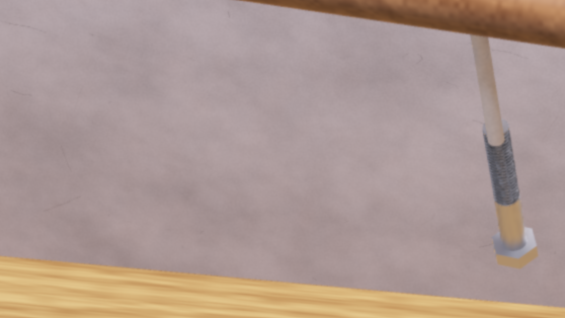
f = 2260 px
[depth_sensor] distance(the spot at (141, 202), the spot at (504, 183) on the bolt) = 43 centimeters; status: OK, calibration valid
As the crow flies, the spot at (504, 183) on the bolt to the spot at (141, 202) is 43 centimeters.
